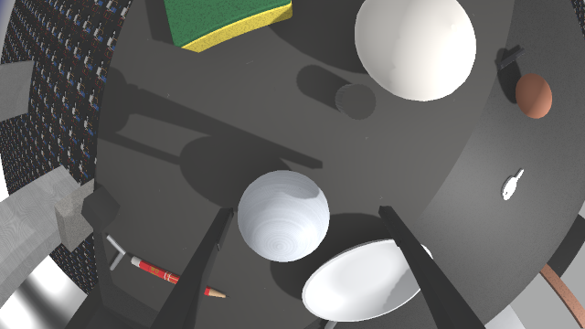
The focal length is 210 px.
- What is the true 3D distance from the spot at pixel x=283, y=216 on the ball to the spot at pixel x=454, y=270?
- approx. 26 centimeters
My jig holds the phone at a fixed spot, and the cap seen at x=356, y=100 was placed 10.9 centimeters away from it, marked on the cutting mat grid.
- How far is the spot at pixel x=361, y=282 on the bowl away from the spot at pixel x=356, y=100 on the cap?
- approx. 17.8 centimeters
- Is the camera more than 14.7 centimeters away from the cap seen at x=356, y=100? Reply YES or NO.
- NO
